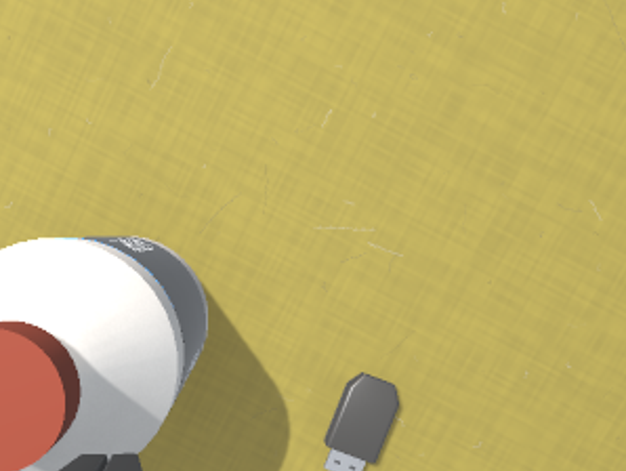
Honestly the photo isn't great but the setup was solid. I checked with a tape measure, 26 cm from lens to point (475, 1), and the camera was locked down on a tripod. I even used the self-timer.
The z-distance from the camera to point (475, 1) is 26 cm.
